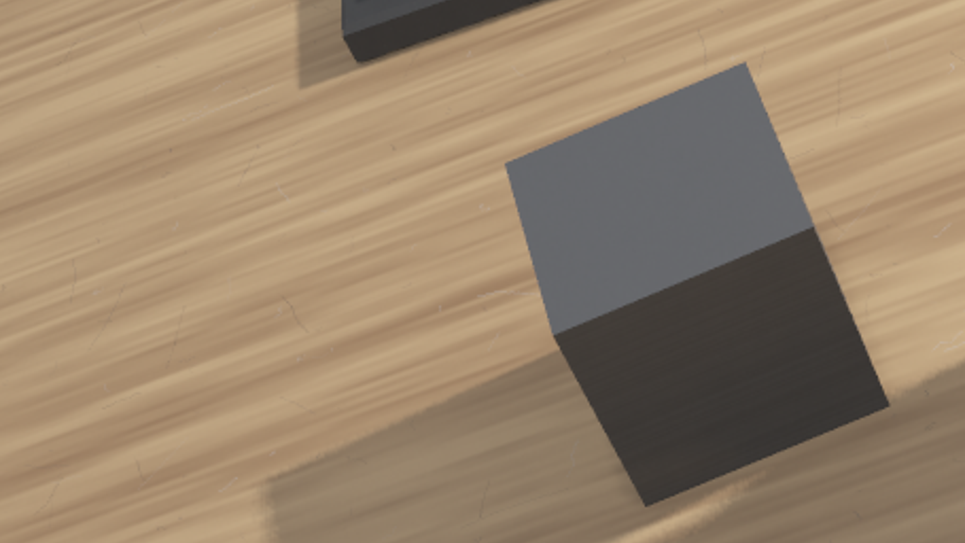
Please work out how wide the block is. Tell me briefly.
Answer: Approximately 57 mm.
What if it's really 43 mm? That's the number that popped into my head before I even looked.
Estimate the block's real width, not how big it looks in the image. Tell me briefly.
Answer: Something like 57 mm.
